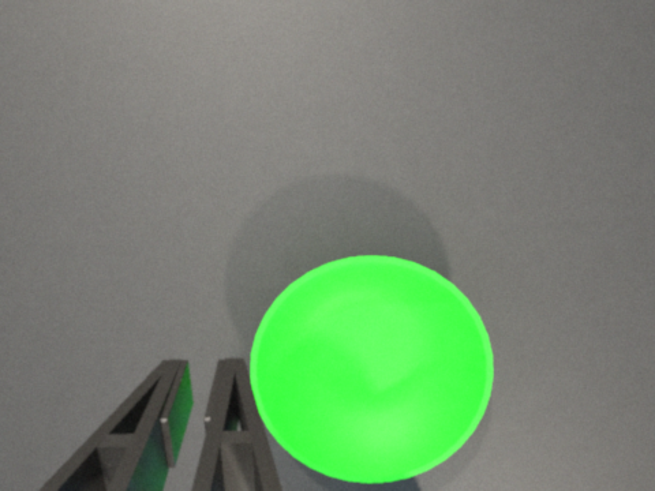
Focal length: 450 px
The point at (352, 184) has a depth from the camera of 0.259 metres.
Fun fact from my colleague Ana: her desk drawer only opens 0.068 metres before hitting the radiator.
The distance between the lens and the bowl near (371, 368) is 0.273 metres.
